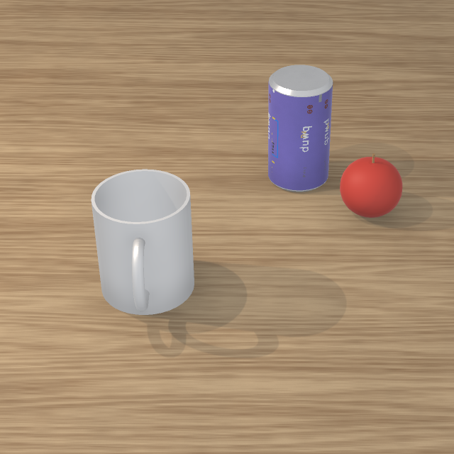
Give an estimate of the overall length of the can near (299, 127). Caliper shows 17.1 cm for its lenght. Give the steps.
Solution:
Actual span ~ 17.1 cm, as given
Answer: 17.1 cm
